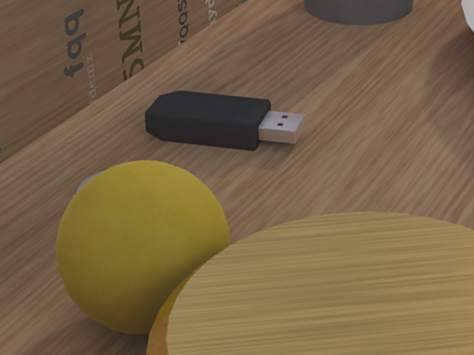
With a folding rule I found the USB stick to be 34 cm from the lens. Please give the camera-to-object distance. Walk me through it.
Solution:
Distance from the camera = 34.0 cm, as given
So the depth is 34.0 cm.
